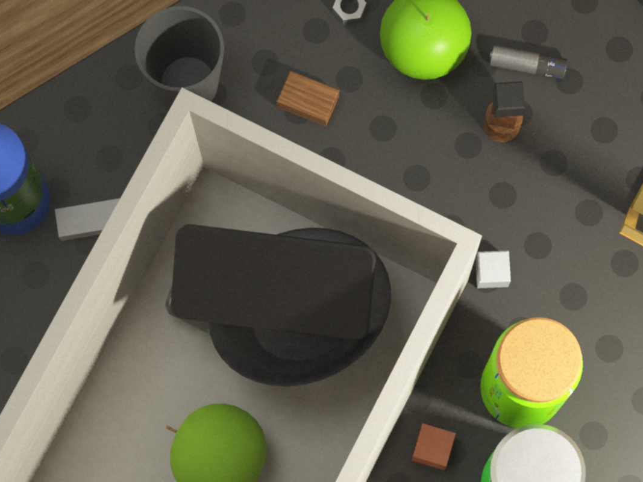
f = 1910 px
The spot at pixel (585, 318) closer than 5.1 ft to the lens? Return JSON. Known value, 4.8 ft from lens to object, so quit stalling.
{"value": true}
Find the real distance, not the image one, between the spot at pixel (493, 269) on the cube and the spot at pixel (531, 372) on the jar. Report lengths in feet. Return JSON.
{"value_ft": 0.5}
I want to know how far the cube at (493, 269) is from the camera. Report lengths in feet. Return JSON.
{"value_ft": 4.8}
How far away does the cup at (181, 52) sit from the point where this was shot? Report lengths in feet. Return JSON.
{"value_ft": 4.9}
